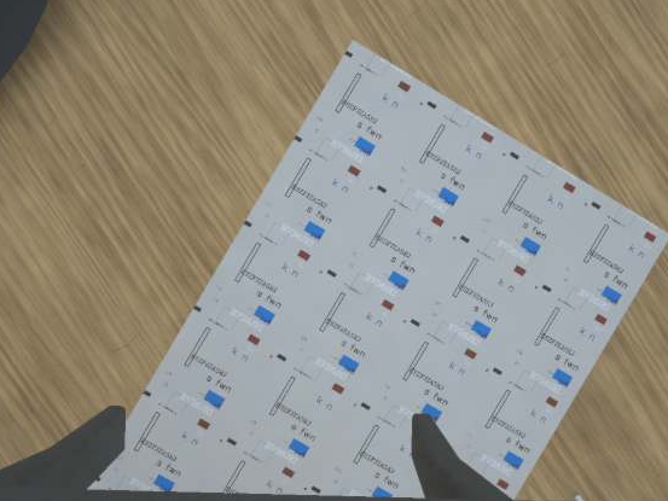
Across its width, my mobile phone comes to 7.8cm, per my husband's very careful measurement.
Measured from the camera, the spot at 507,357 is 33cm away.
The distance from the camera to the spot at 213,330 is 32cm.
